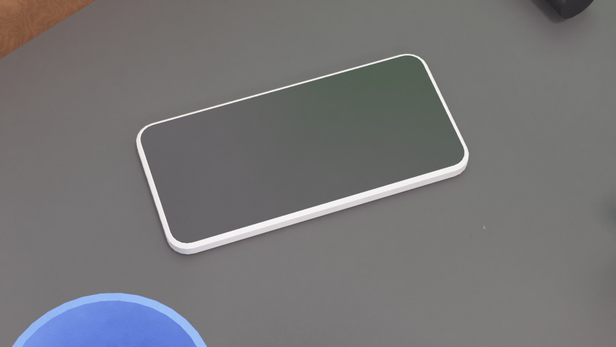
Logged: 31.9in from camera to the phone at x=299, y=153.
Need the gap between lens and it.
31.9in
